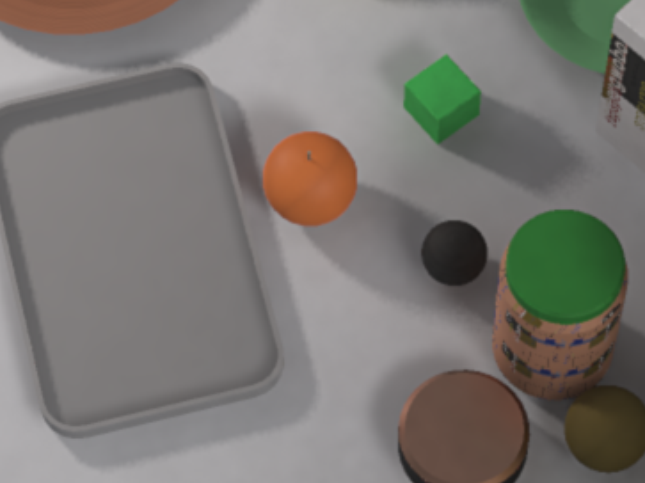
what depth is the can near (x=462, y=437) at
1.81 meters.

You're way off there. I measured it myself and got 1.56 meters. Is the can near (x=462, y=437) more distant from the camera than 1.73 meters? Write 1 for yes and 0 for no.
0

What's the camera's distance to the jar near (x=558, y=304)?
The camera is 1.5 meters from the jar near (x=558, y=304).

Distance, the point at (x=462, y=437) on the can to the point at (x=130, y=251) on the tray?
0.23 meters

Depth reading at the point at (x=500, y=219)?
Depth: 1.65 meters.

